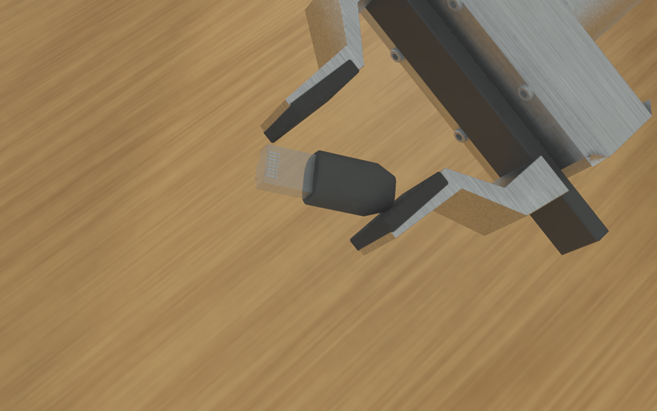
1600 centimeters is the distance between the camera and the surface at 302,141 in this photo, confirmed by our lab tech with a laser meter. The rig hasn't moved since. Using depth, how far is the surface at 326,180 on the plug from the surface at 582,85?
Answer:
~8.4 centimeters
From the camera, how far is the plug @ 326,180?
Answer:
~30.4 centimeters
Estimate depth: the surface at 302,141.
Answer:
That 1600 centimeters doesn't fit this picture. I'd estimate 46.6 centimeters.
